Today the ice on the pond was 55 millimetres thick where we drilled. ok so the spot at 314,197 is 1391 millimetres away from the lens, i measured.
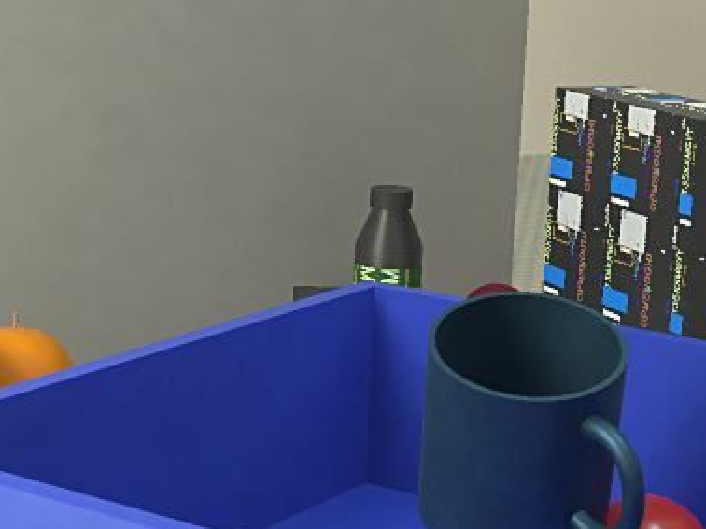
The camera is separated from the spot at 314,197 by 1391 millimetres.
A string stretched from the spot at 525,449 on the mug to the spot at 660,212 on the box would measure 403 millimetres.
